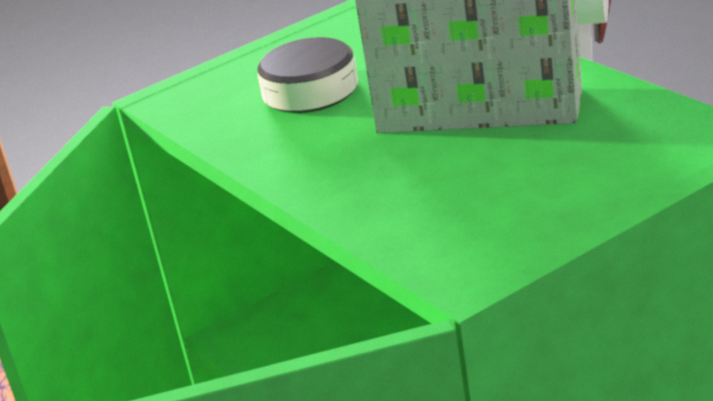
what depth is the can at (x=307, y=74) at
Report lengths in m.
approximately 1.187 metres
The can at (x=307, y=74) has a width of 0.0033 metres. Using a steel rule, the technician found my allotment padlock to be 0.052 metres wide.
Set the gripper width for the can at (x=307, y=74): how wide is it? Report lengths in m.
0.0033 metres can't be right. It looks like about 0.083 metres.
